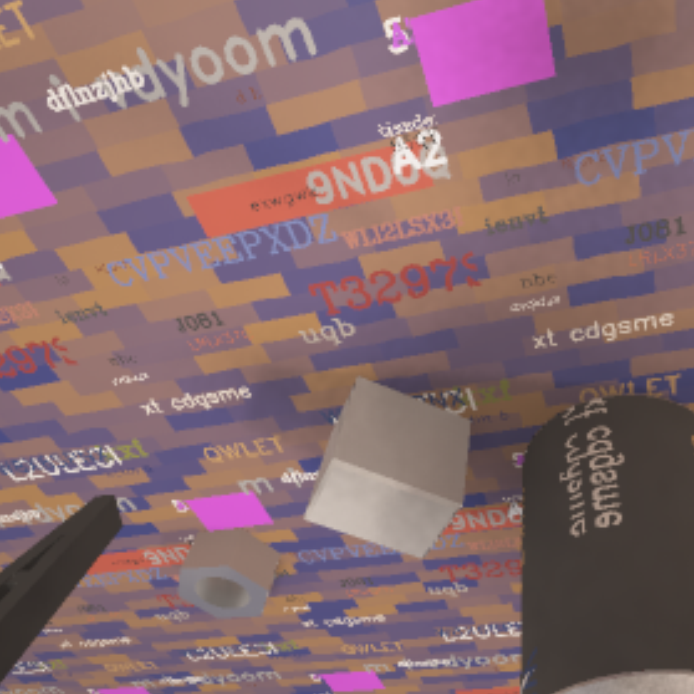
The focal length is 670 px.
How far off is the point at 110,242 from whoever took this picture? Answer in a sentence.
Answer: The point at 110,242 sits 23.2 cm from the camera.
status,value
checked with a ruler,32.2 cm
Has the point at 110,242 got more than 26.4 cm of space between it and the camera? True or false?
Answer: True
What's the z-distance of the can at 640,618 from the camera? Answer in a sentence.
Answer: The can at 640,618 is at a depth of 20.7 cm.
